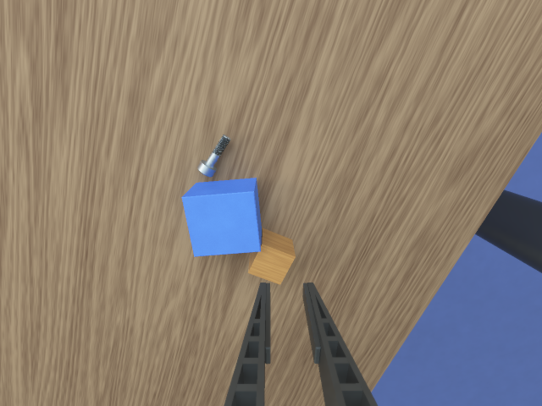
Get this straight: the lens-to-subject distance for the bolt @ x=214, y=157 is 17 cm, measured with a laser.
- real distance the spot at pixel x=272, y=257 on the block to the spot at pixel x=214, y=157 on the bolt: 7.9 cm
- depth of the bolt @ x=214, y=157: 17 cm
